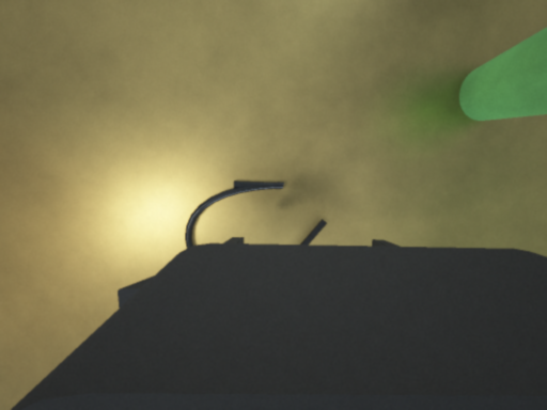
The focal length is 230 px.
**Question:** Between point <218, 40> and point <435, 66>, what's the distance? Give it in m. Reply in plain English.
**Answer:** Measured point to point, point <218, 40> and point <435, 66> are 0.19 m apart.

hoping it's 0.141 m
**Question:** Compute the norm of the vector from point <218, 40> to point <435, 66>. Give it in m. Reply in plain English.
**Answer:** The straight-line distance between point <218, 40> and point <435, 66> is 0.19 m.

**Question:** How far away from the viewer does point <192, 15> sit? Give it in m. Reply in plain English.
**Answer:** Along the camera's viewing axis, point <192, 15> is 0.188 m out.

